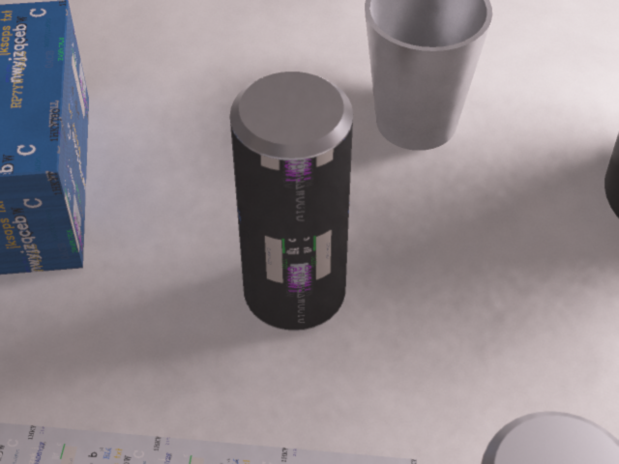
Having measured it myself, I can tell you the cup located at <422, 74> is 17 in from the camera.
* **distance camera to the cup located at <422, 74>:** 17 in
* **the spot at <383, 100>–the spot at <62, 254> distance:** 6 in
